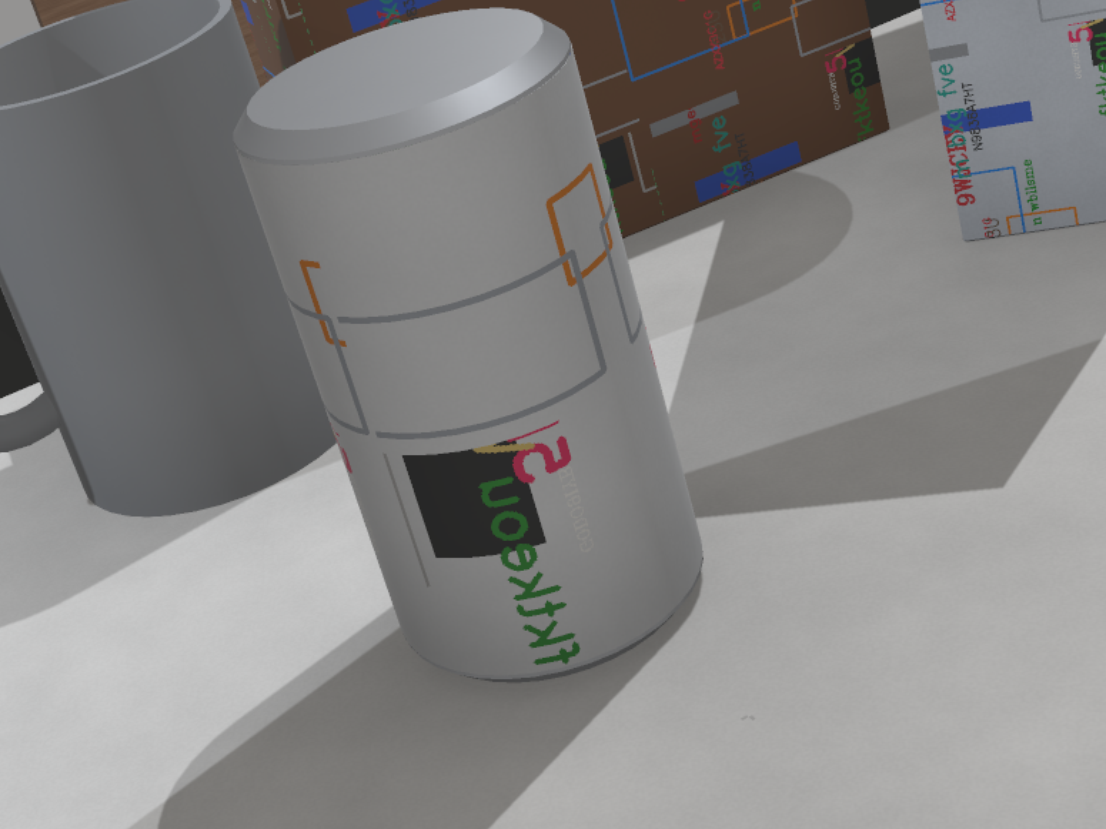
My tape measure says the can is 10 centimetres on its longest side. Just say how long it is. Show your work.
Real size ≈ 10.0 cm (your figure)
Answer: 10.0 cm
